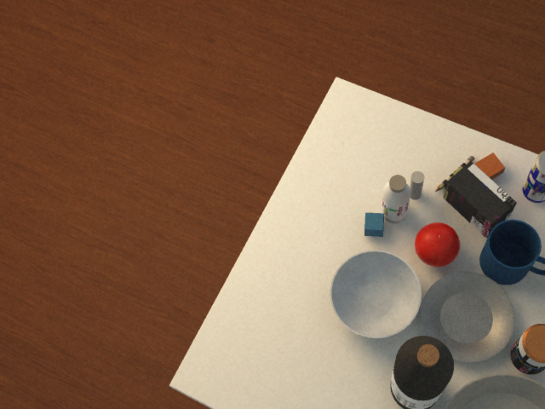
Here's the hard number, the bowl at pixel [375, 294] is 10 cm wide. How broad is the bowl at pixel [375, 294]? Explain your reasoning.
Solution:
Actual span ≈ 10.0 cm, as given
Answer: 10.0 cm
